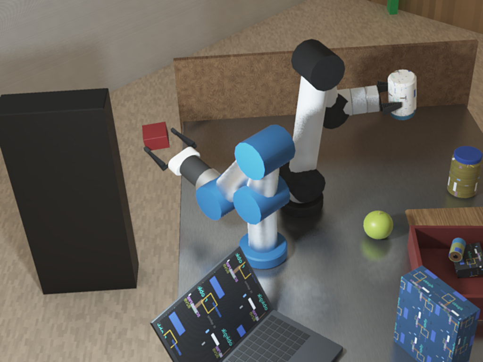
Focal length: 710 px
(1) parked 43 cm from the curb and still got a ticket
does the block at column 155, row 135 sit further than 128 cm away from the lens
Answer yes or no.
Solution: Yes
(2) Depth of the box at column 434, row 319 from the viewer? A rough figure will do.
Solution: 148 cm
